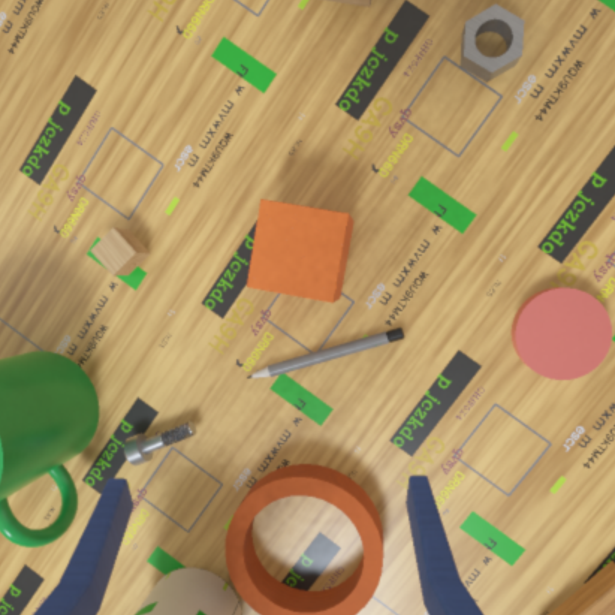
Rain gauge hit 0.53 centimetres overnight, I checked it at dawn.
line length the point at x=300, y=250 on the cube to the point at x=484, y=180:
12 centimetres.
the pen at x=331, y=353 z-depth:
35 centimetres.
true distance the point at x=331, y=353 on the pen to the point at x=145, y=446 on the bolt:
14 centimetres.
